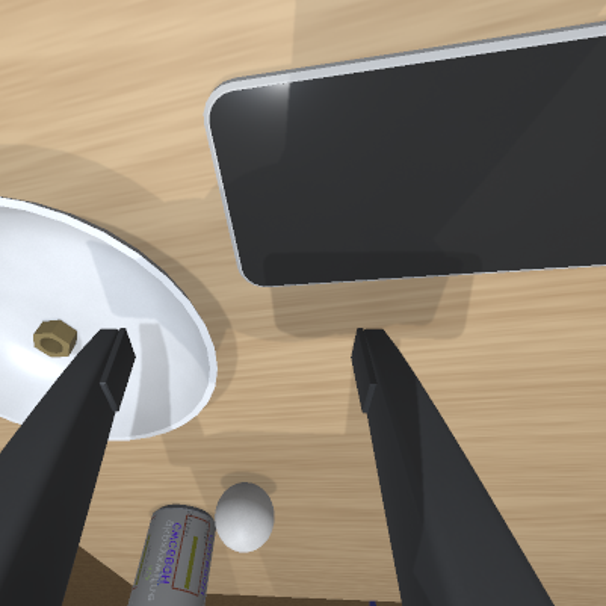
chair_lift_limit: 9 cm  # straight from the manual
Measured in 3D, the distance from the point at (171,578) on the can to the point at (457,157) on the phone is 31 cm.
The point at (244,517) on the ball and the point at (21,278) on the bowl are 19 cm apart.
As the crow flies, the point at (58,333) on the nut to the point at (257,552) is 31 cm.
